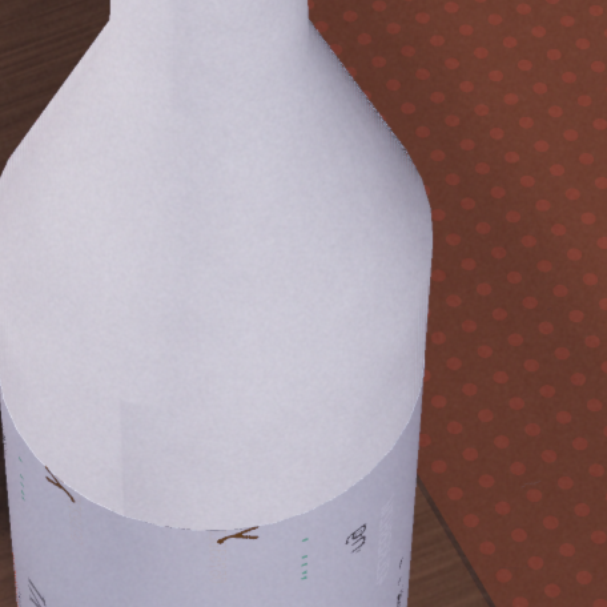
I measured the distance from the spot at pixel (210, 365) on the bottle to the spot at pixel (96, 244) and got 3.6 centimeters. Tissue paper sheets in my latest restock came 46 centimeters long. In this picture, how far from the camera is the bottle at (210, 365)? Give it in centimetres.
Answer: 83.8
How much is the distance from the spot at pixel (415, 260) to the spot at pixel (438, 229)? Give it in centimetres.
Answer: 153.1
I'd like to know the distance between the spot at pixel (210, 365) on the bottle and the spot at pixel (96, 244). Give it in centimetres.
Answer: 3.6
